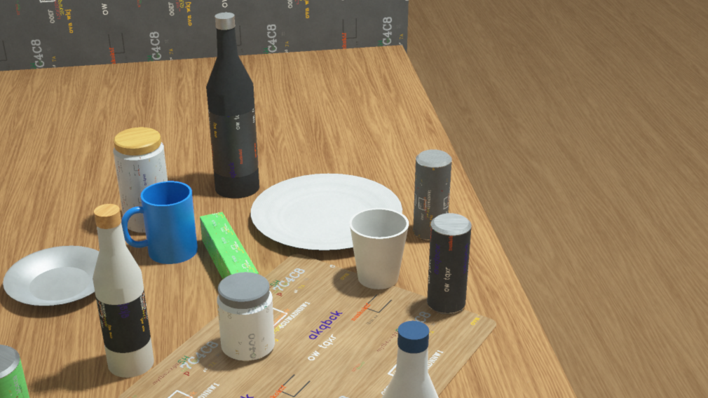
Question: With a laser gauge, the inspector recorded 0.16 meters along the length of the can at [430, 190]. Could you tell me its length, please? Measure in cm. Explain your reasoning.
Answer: Actual size ≈ 16.0 cm, as given
There's nothing to calculate: the length is 16.0 cm.
